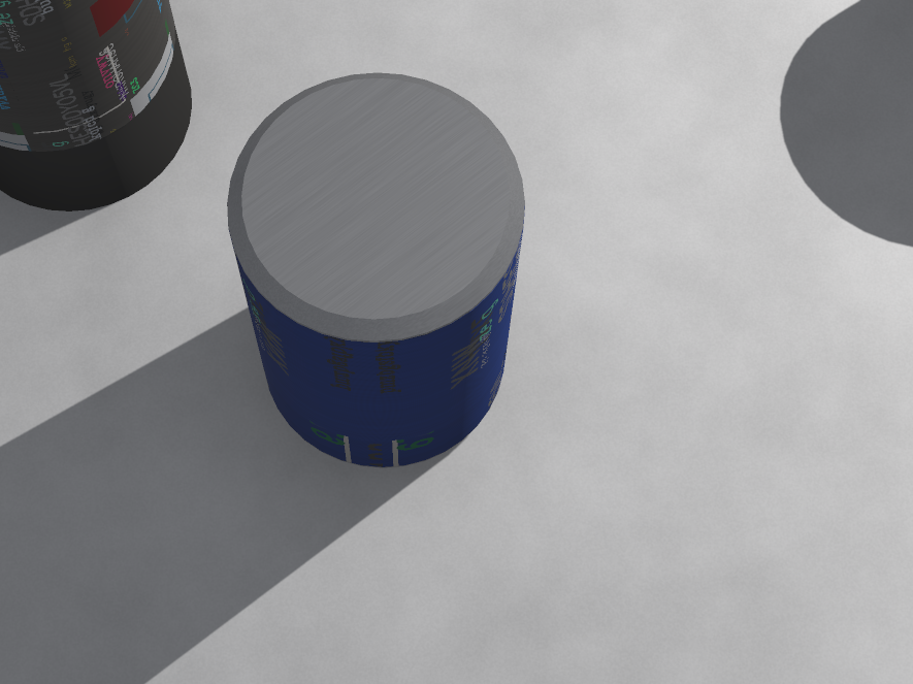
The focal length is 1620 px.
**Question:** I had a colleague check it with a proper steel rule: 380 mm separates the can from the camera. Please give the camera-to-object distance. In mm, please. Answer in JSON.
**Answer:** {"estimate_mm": 380}

